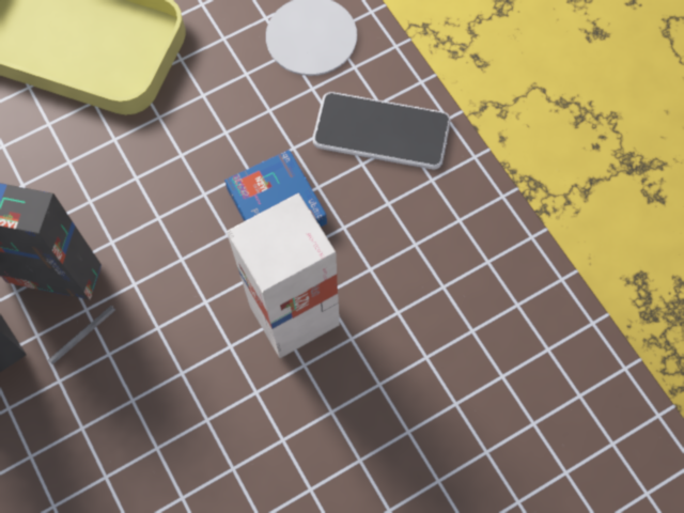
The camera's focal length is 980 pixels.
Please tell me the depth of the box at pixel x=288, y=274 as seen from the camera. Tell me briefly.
Depth: 81.3 centimetres.
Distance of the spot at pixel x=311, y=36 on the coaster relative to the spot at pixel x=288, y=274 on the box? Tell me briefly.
approx 41.6 centimetres
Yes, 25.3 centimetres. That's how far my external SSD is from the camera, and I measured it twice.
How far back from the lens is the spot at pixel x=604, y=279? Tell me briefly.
195.4 centimetres from the camera.
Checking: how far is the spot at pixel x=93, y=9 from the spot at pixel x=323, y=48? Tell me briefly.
Straight line: 27.6 centimetres.
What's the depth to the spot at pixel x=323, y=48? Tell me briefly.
112.6 centimetres from the camera.
